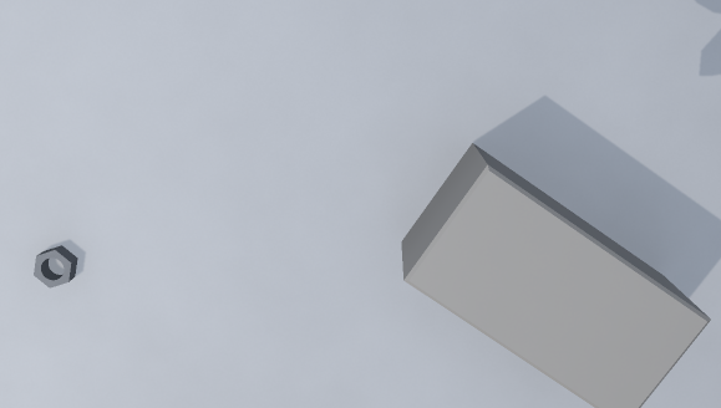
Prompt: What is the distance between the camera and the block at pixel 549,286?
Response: It's roughly 0.261 m from the lens.

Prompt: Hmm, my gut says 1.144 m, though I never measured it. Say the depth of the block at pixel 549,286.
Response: I'd say 0.261 m.

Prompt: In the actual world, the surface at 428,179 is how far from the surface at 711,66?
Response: Straight line: 0.108 m.

